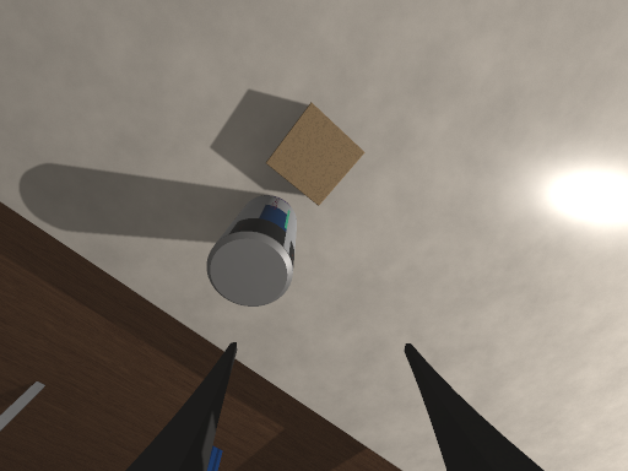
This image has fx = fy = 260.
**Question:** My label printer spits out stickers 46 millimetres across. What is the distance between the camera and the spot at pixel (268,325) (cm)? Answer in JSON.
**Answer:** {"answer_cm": 37.1}

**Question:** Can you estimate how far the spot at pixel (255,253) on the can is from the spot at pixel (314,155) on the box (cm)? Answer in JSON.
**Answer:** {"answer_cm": 11.4}

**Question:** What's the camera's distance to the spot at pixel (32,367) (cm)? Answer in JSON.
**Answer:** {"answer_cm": 147.5}

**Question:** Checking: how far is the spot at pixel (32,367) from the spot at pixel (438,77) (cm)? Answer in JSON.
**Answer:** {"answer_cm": 226.7}

